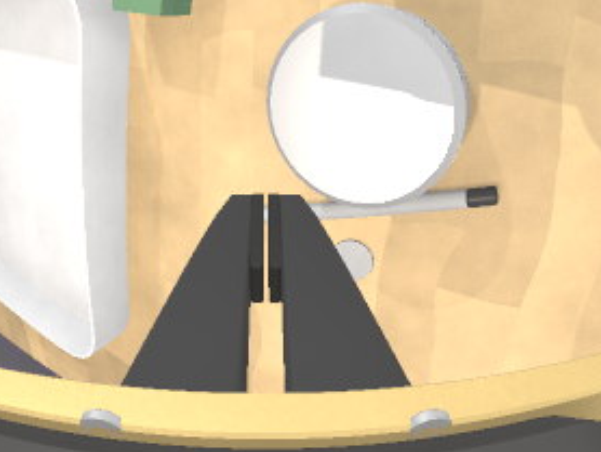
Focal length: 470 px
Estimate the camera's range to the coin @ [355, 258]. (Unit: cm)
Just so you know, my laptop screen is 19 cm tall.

Roughly 24.4 cm.

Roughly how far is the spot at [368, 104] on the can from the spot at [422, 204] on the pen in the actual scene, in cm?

Close to 5.9 cm.

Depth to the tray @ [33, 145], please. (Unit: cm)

Roughly 32.3 cm from the viewpoint.

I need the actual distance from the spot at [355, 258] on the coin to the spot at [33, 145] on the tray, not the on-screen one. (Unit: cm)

Somewhere around 26.2 cm.

